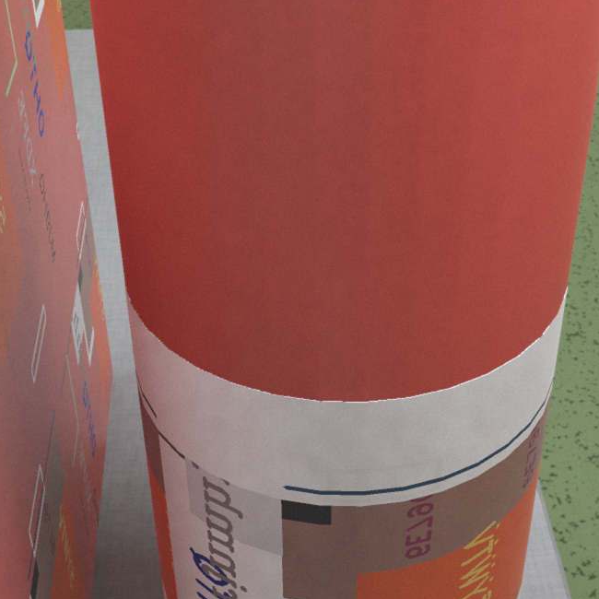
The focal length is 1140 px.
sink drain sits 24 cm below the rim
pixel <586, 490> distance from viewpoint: 132.9 cm
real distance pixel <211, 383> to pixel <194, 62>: 6.2 cm
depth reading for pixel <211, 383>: 20 cm
